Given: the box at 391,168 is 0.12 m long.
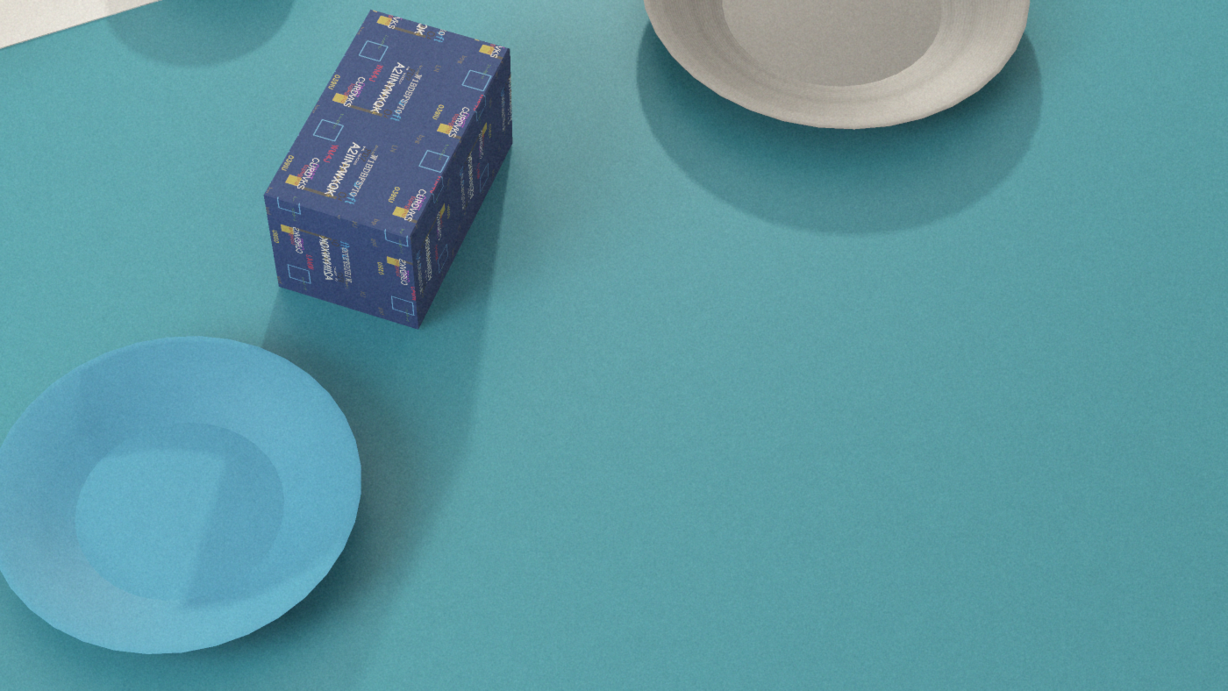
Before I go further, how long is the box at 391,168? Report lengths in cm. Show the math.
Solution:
Physical size: about 12.0 cm (your figure)
There's nothing to calculate: the length is 12.0 cm.
